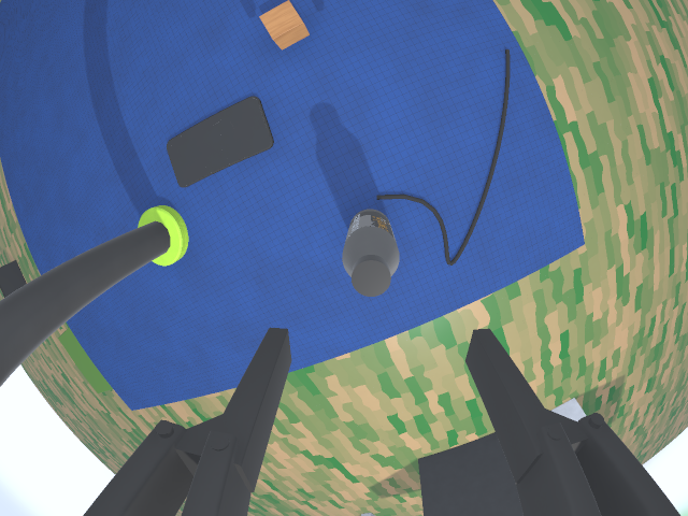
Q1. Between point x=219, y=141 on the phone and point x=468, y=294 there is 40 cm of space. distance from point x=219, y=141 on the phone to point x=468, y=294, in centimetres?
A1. It's 40 cm.

